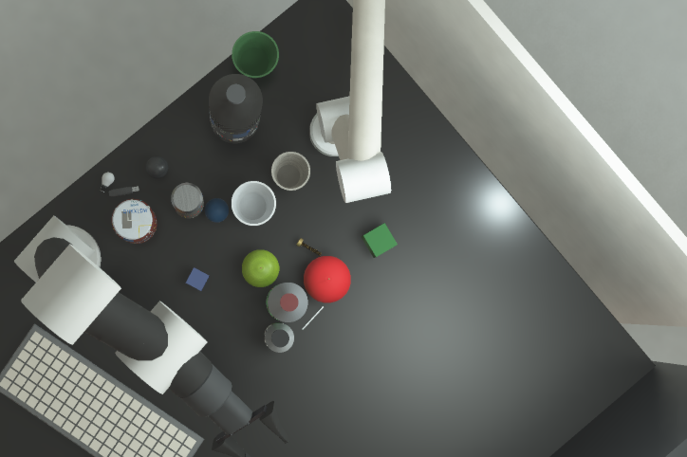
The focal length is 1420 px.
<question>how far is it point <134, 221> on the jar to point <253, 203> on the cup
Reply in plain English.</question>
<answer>The Euclidean distance from point <134, 221> on the jar to point <253, 203> on the cup measures 0.24 m.</answer>
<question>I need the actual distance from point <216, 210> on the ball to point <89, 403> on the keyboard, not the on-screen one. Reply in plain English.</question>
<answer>As the crow flies, point <216, 210> on the ball to point <89, 403> on the keyboard is 0.4 m.</answer>
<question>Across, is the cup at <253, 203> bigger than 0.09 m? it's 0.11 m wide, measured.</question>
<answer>yes</answer>
